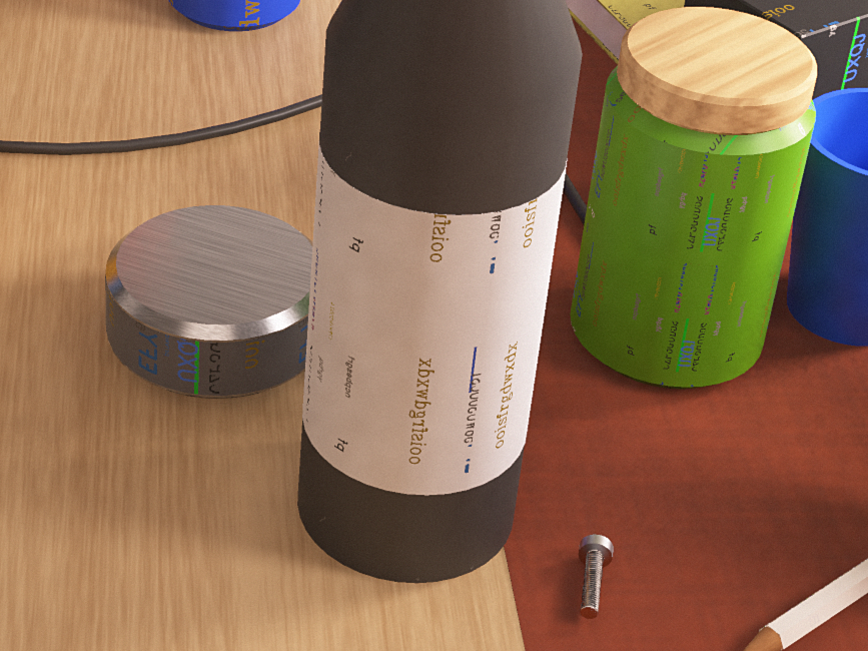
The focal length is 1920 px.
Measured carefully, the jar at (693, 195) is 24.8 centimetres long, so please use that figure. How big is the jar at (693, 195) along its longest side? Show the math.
Physical size: about 24.8 cm (your figure)
No estimate is needed, so the answer is 24.8 cm.
